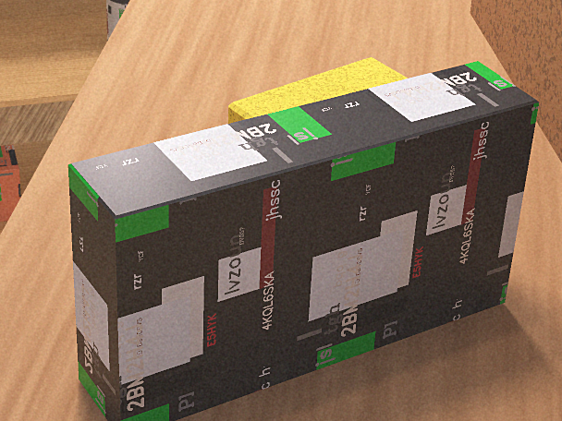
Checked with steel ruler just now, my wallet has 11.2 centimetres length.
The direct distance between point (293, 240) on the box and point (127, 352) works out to 6.8 centimetres.
